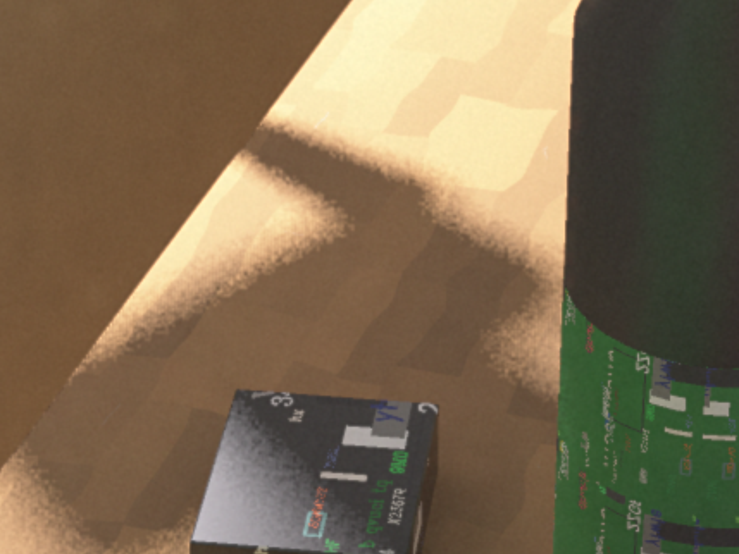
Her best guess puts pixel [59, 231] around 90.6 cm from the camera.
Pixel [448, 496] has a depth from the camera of 96.1 cm.
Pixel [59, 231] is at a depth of 168.2 cm.
